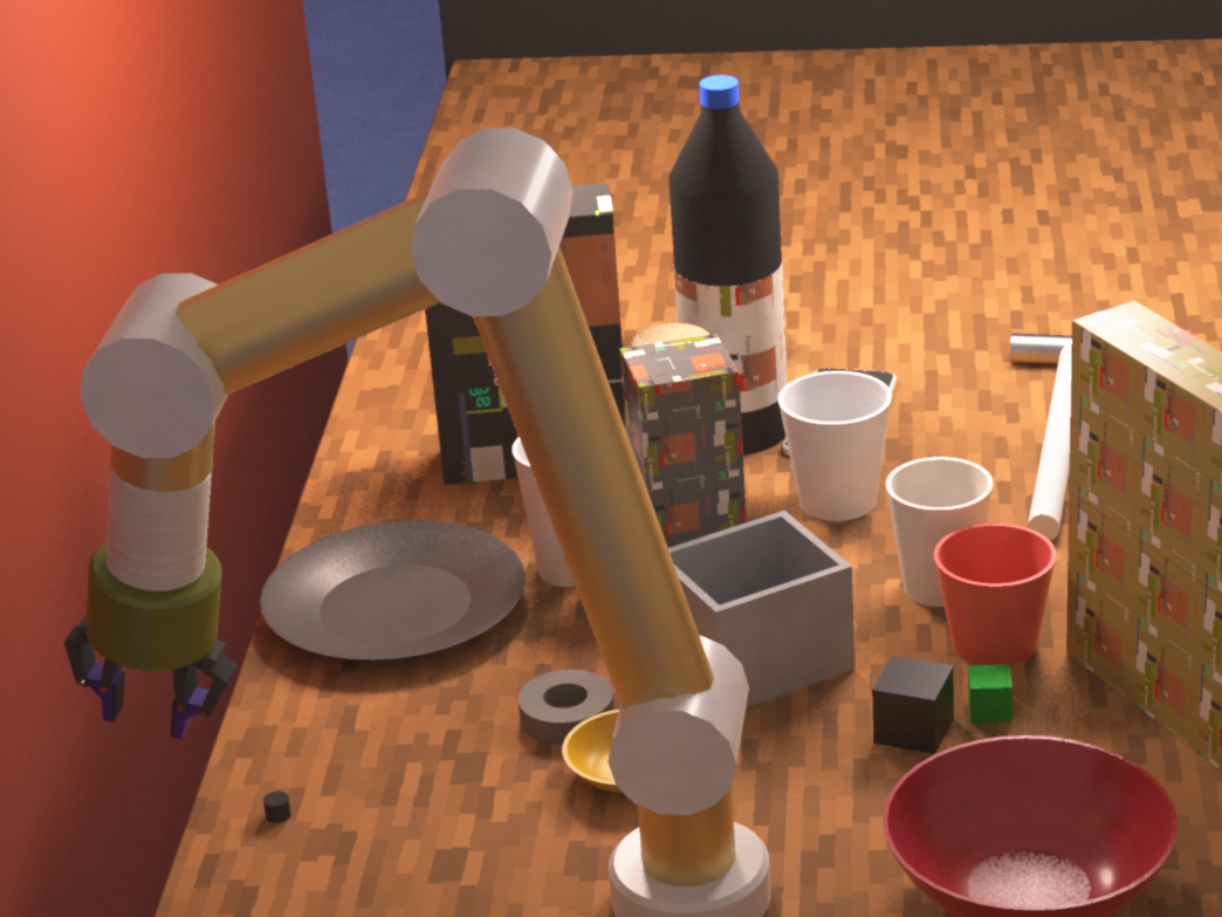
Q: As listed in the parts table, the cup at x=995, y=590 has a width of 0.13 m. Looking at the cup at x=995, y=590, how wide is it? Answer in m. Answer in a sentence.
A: The stated value is 0.13 m.
